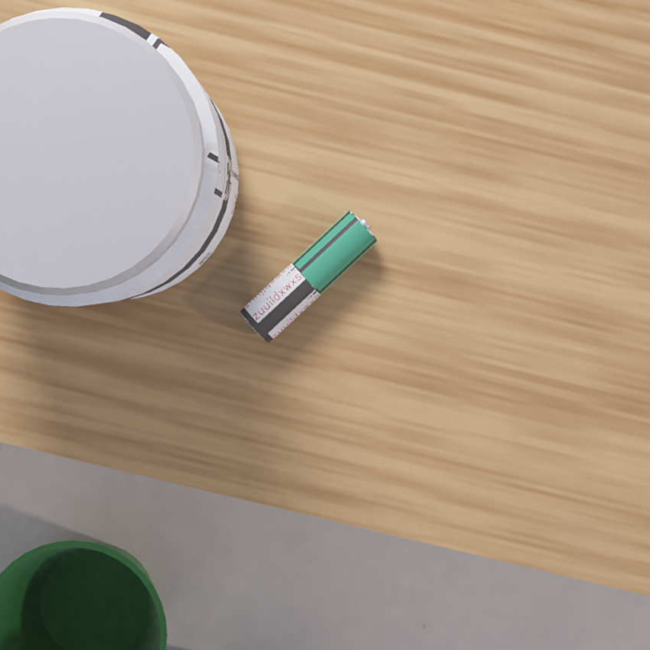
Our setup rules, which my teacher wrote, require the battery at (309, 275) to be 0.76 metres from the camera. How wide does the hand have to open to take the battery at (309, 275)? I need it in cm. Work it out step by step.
Depth ≈ 63.7 cm
Endpoints: (295, 259), (324, 291)
Span in pixels = √((324 − 295)² + (291 − 259)²) = 43 px
Focal length ≈ 1930 px
Actual span = depth × span in pixels / focal length = 63.7 × 43 / 1930 = 1.4 cm
